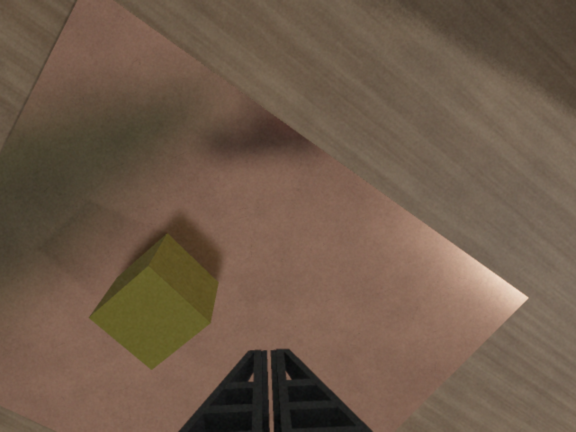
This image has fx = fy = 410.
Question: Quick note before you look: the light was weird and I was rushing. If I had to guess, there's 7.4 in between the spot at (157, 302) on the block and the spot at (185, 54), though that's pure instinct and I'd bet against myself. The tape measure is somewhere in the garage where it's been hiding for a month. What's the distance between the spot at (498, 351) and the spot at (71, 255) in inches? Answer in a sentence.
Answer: The 3D distance between the spot at (498, 351) and the spot at (71, 255) comes to 12.9 in.

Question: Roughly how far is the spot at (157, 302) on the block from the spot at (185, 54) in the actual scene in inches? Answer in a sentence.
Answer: Between the spot at (157, 302) on the block and the spot at (185, 54), the distance is 5.8 in.

